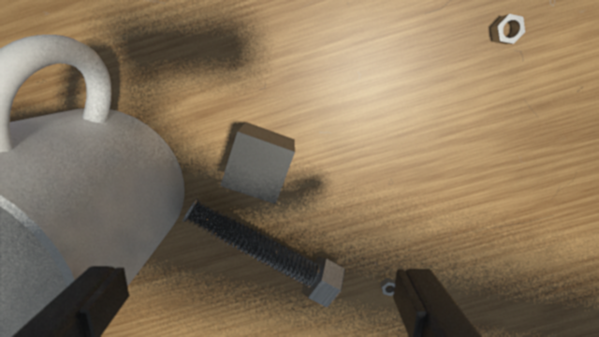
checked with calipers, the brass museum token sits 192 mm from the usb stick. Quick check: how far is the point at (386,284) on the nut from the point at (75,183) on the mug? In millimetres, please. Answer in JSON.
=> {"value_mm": 183}
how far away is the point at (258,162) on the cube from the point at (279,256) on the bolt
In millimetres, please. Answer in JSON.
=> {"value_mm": 64}
